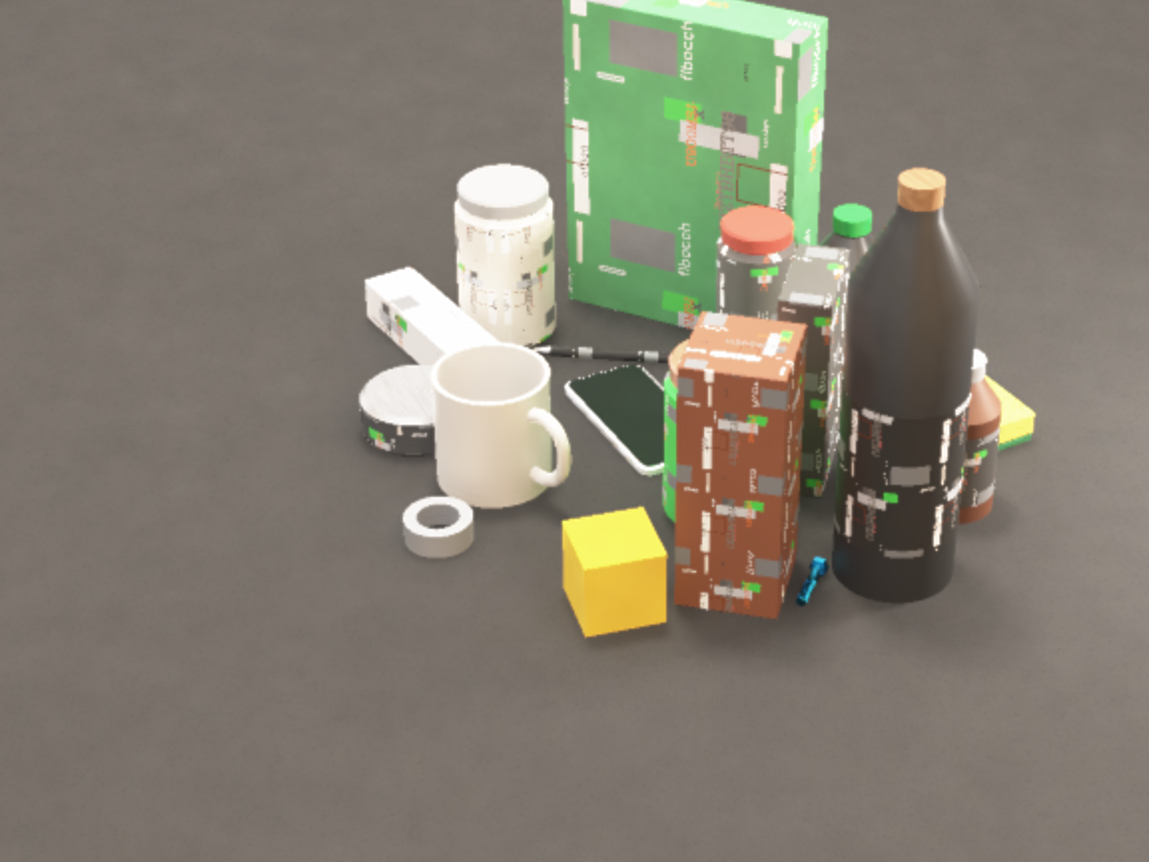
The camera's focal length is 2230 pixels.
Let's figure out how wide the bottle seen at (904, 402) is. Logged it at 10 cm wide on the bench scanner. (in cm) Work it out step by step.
Real size ≈ 10.0 cm (your figure)
Answer: 10.0 cm
